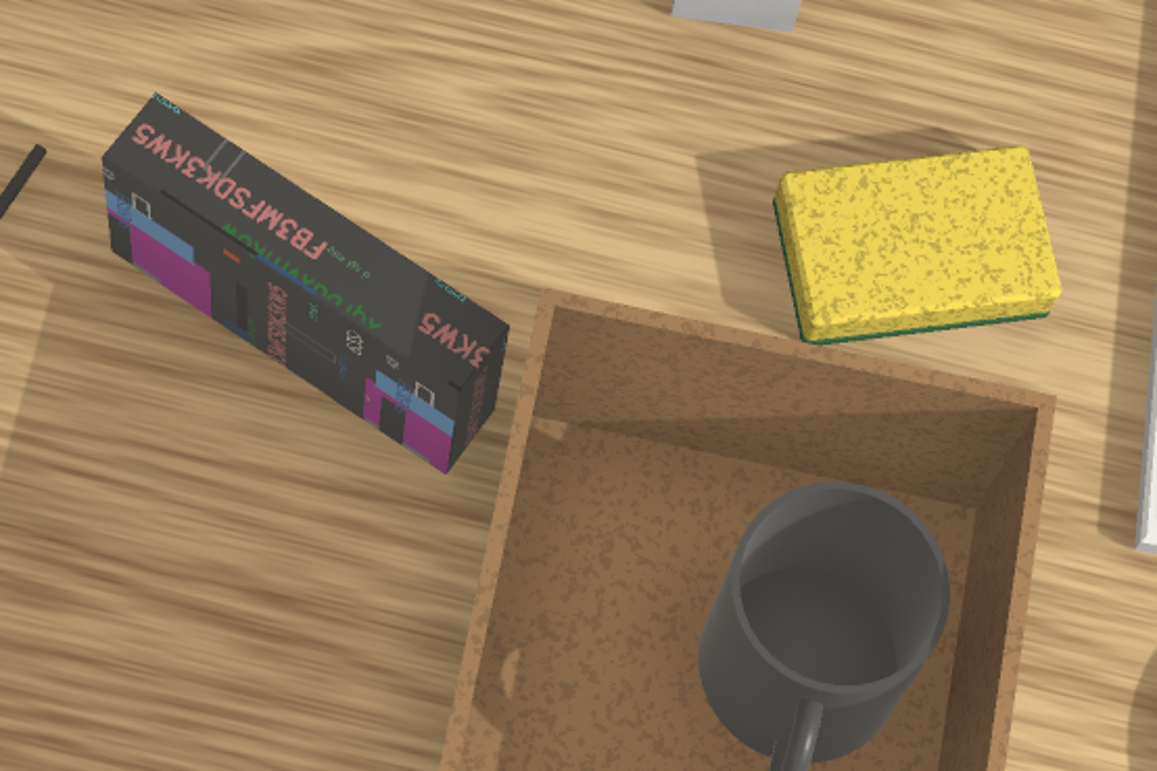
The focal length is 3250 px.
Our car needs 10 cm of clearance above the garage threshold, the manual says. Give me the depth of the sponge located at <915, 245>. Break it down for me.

True size ≈ 7.4 cm
Edges: (906, 159), (927, 331)
Apparent size = √((927 - 906)² + (331 - 159)²) = 173 px
Distance = focal length · true size / apparent size = 3250 · 7.4 / 173 = 139.0 cm
